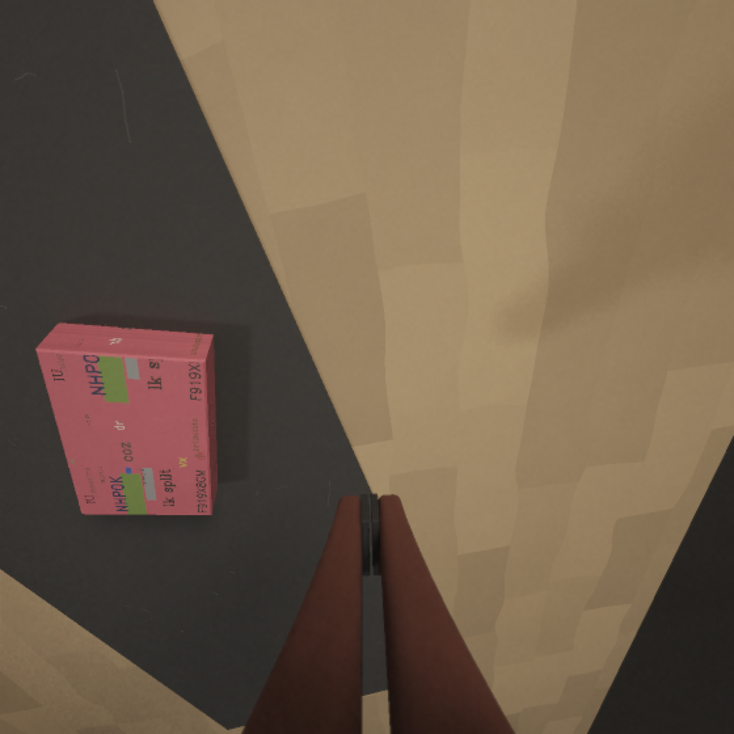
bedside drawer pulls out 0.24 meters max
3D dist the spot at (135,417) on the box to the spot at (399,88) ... 0.166 meters.
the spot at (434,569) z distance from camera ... 0.332 meters.
